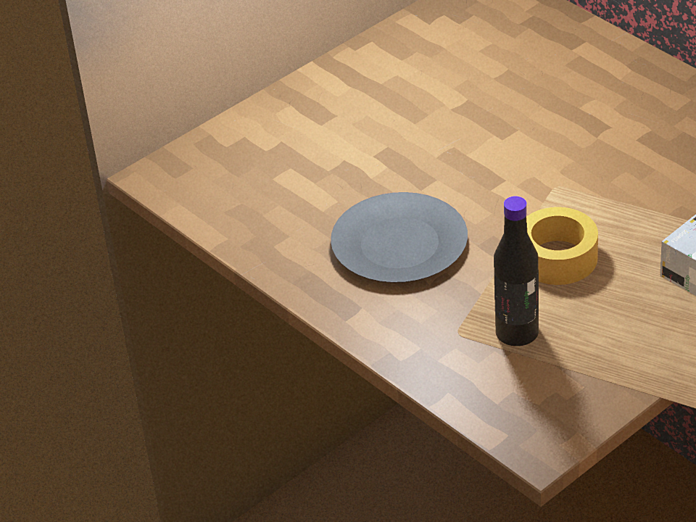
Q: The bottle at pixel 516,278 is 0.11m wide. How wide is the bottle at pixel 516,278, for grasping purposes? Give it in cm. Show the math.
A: Real span ~ 11.0 cm (as stated)
No estimate is needed, so the answer is 11.0 cm.
